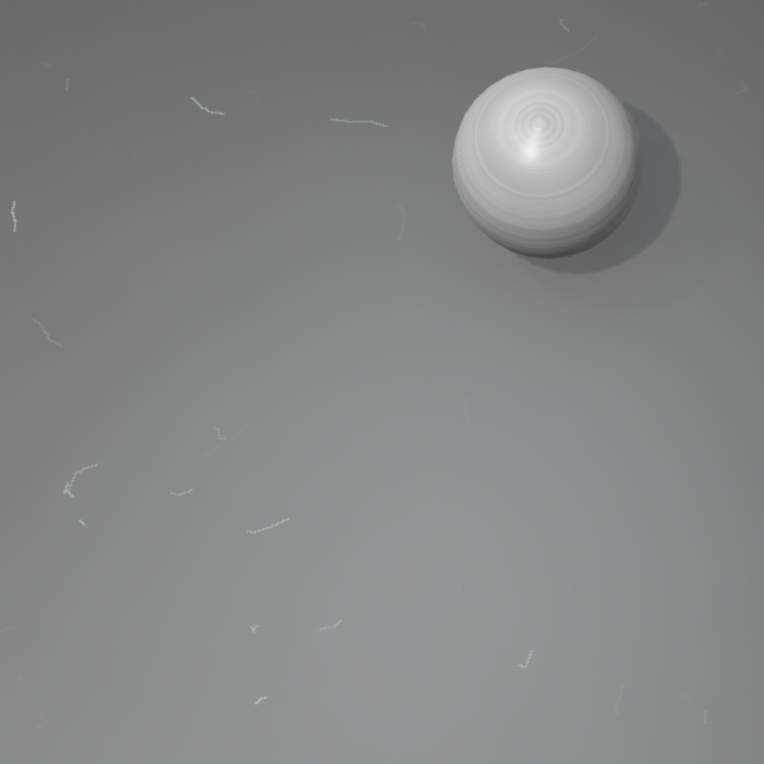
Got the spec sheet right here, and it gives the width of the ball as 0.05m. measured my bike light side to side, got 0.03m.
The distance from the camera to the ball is 1.02m.
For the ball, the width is 0.05m.
